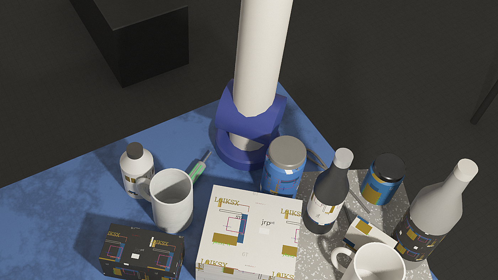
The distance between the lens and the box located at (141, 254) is 0.92 m.
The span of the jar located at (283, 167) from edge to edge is 0.071 m.
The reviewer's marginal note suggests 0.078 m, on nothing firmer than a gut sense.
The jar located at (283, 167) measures 0.071 m across.
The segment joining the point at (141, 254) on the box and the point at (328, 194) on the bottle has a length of 0.334 m.
